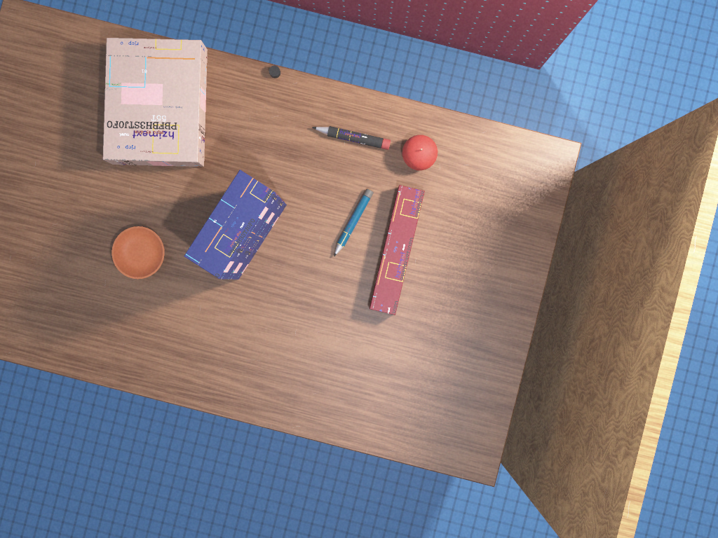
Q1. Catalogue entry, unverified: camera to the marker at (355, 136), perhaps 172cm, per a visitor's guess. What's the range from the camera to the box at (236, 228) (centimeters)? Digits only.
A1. 123.4

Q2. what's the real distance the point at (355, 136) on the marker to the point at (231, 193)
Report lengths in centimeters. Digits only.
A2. 28.6

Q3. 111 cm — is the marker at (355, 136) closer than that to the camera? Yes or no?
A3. No

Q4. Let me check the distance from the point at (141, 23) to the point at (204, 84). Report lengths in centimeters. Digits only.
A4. 92.2

